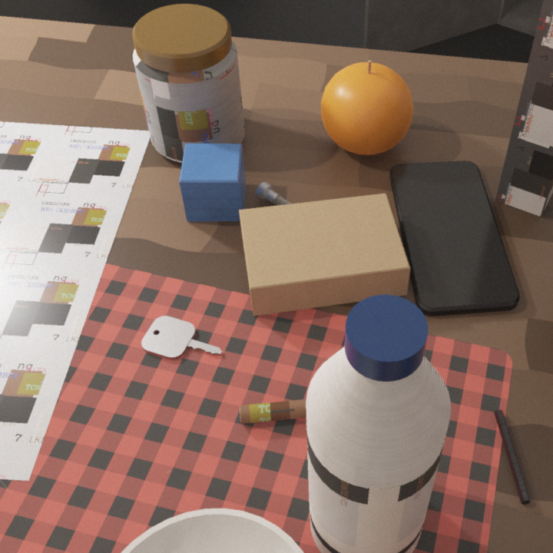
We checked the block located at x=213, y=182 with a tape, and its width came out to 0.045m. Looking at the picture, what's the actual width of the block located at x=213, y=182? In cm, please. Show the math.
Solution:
Actual span ≈ 4.5 cm, as given
So the width is 4.5 cm.
